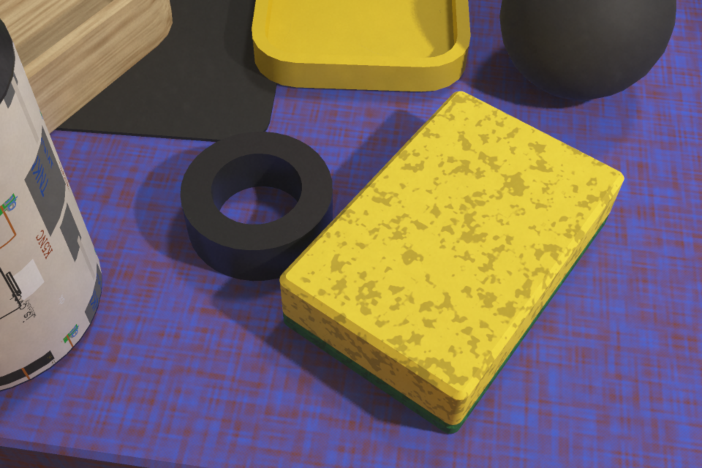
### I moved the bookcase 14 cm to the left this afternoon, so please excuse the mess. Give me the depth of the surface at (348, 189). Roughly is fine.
33 cm

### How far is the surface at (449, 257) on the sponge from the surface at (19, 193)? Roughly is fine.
13 cm

